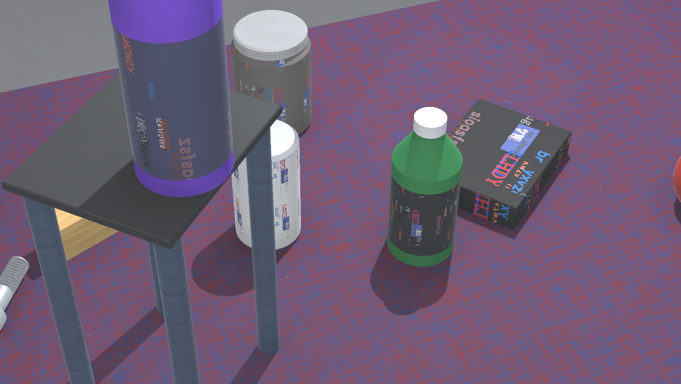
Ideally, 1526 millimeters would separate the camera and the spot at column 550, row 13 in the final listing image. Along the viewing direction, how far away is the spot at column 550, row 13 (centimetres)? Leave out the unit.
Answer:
136.7
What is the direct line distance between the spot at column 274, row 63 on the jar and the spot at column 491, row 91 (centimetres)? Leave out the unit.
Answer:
28.8
